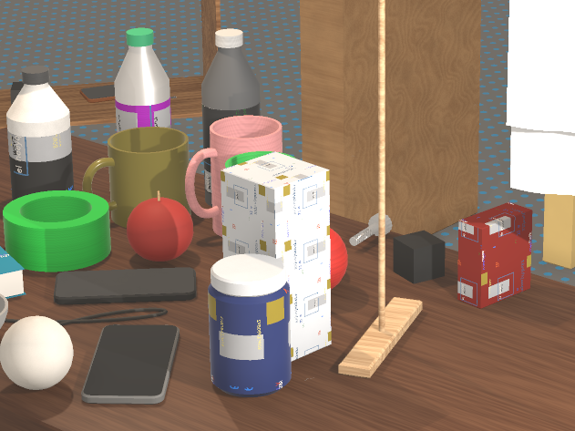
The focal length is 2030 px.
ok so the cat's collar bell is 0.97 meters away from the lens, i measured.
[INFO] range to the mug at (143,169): 2.2 meters
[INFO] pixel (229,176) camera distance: 1.8 meters
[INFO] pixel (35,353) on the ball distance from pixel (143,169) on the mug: 0.4 meters
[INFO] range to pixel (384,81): 1.8 meters
